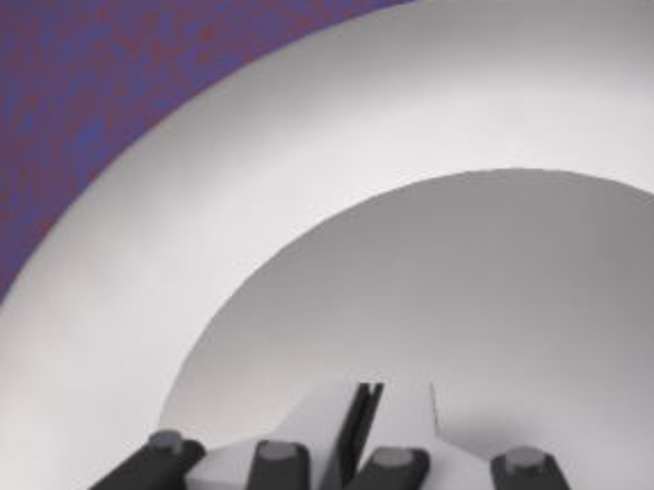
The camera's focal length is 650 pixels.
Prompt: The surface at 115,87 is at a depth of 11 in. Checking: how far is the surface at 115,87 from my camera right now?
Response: 11 in.

